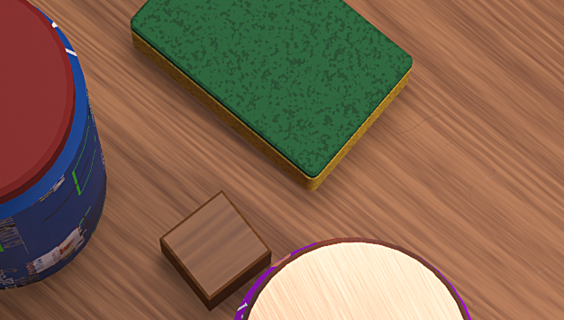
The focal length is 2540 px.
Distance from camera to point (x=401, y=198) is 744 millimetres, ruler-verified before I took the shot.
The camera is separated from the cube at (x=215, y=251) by 717 millimetres.
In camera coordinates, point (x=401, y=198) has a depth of 744 millimetres.
